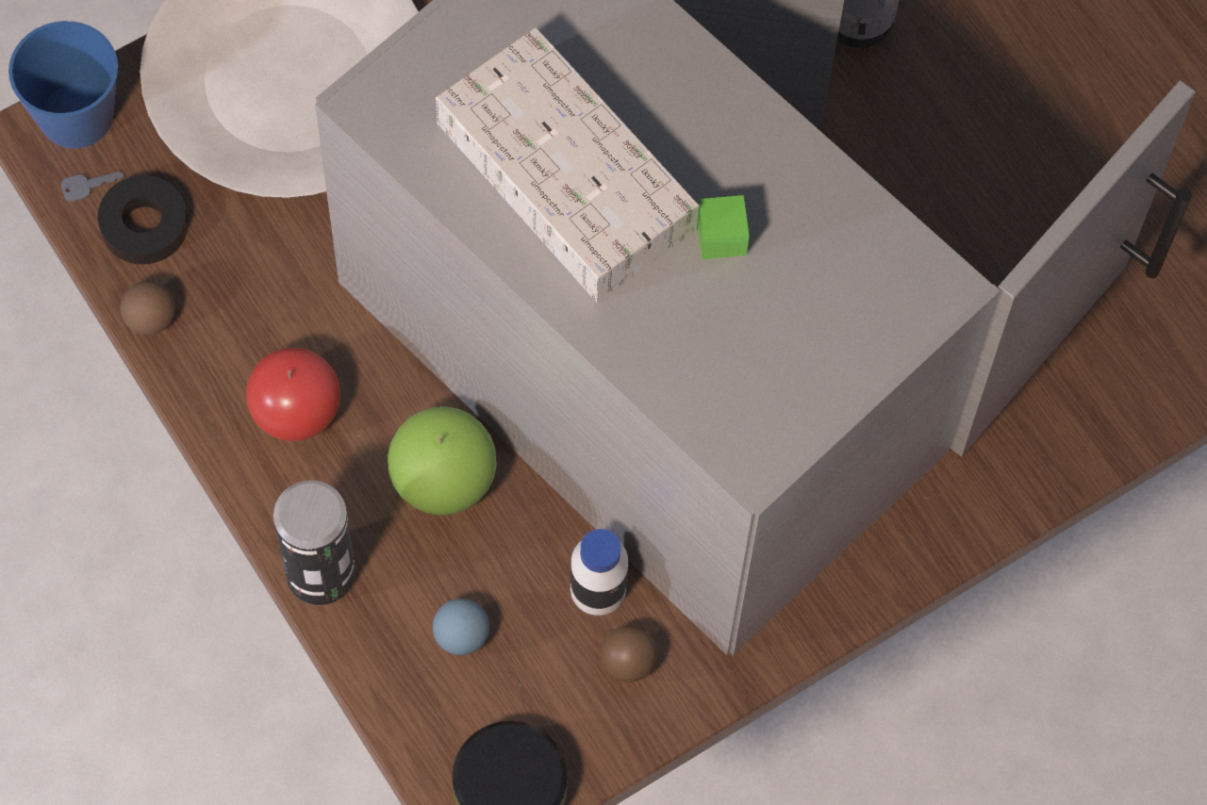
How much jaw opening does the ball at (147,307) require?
0.04 m

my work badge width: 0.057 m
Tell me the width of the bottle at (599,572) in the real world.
0.04 m

